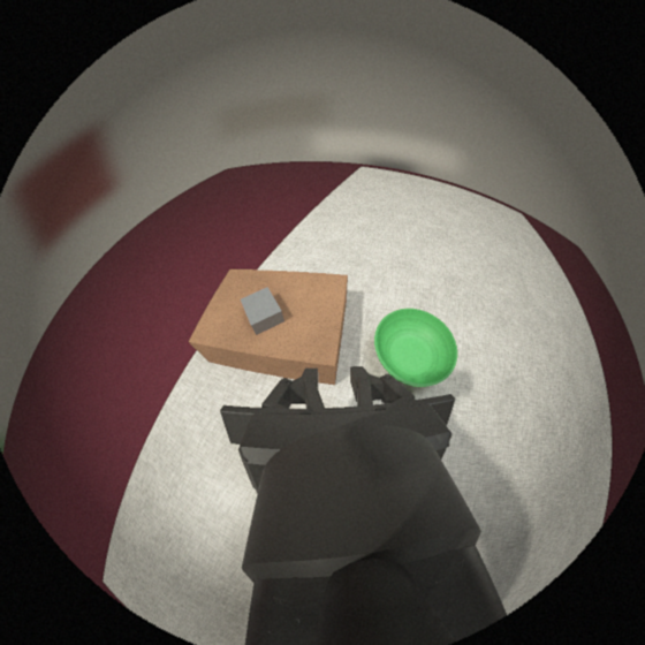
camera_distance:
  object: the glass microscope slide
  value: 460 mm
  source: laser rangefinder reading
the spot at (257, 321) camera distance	211 mm
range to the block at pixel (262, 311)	218 mm
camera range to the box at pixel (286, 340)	218 mm
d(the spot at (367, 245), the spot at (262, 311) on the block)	280 mm
